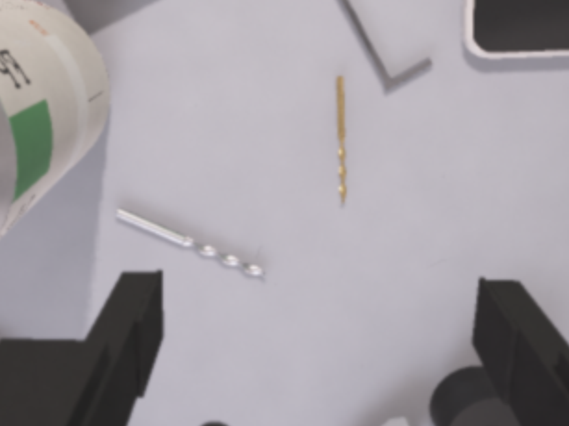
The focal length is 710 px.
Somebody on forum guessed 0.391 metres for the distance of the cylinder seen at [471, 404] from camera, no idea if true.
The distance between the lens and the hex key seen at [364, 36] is 0.266 metres.
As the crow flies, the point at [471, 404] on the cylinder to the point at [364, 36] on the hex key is 0.153 metres.
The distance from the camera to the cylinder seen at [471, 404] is 0.289 metres.
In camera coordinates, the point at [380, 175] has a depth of 0.286 metres.
